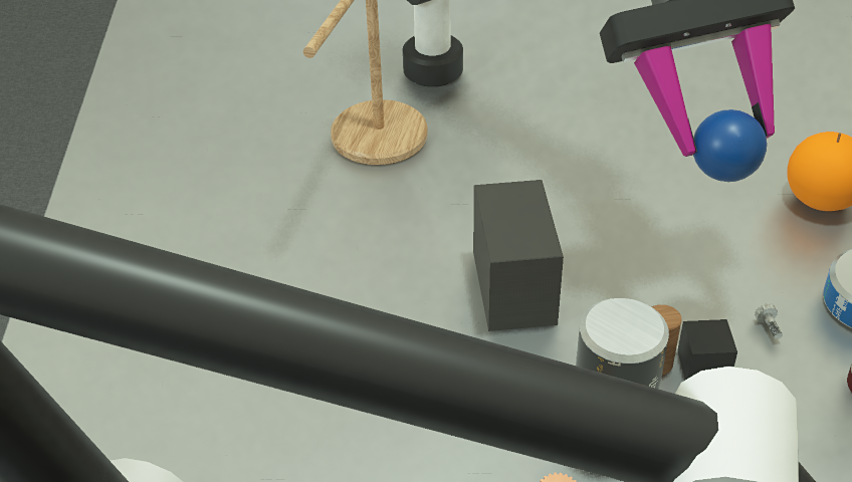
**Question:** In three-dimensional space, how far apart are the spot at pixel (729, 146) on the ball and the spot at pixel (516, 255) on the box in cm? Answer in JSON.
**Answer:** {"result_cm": 20}

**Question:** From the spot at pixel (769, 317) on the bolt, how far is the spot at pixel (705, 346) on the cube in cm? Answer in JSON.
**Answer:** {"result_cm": 9.2}

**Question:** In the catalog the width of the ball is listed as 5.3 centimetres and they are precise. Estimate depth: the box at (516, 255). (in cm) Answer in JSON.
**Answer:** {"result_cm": 97.4}

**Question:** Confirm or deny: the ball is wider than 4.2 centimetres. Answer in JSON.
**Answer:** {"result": true}

